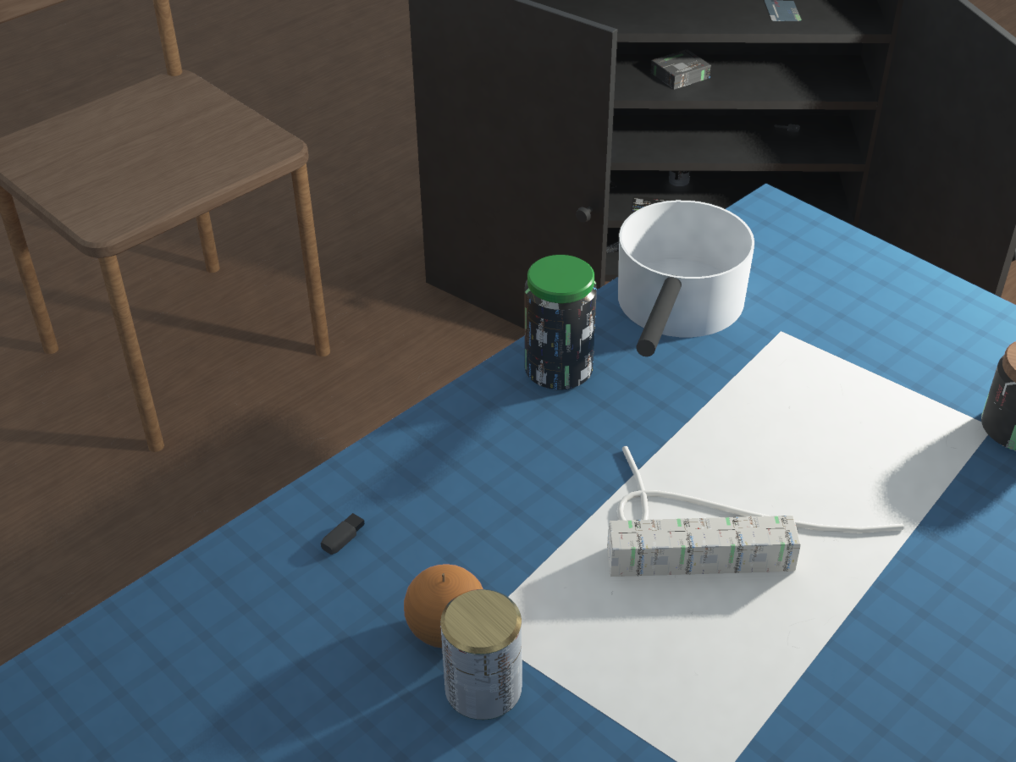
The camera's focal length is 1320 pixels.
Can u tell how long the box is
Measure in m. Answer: 0.2 m
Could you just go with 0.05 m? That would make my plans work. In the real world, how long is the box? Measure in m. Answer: 0.2 m
